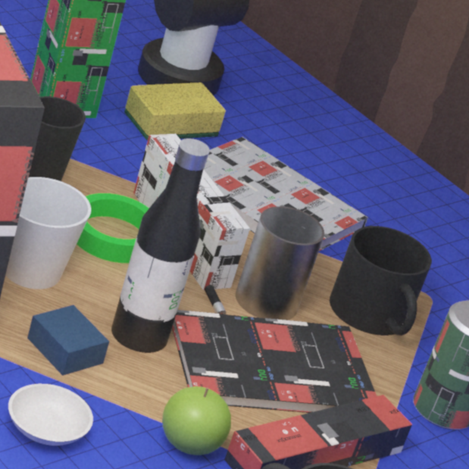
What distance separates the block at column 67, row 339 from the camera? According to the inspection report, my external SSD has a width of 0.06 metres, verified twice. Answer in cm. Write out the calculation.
Real size: about 7.4 cm
Endpoints: (41, 313), (93, 366)
Apparent size = sqrt((93 - 41)^2 + (366 - 313)^2) = 74 px
Focal length: about 1750 px
Distance = focal length * real size / apparent size = 1750 * 7.4 / 74 = 175.0 cm
